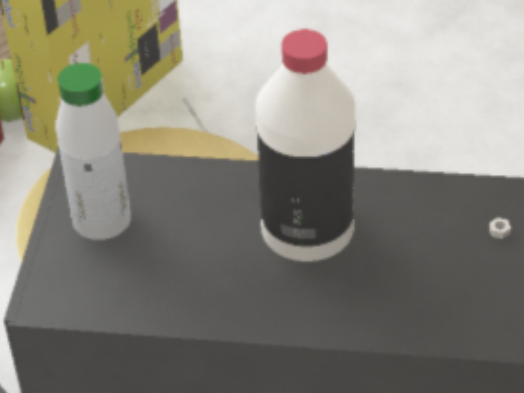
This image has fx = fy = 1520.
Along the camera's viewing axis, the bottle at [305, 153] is 101 cm out.
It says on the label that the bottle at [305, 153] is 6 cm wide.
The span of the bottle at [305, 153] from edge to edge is 6 cm.
